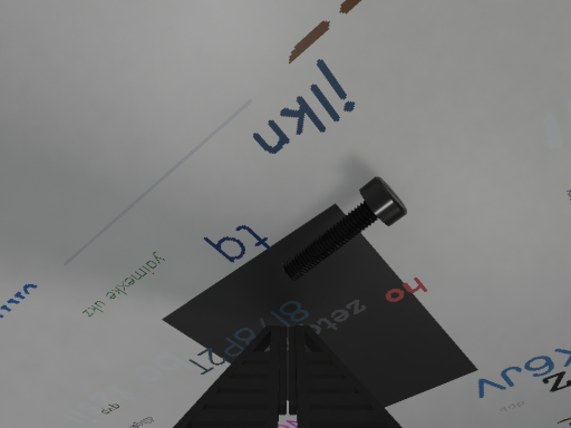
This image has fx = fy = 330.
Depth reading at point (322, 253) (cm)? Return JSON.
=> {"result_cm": 8.4}
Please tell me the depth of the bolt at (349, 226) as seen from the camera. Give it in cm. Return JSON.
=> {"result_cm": 8}
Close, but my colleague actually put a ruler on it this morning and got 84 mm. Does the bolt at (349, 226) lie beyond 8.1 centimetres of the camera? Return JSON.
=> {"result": true}
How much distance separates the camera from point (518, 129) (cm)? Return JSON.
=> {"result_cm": 8}
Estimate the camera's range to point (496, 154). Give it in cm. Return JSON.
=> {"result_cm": 8.3}
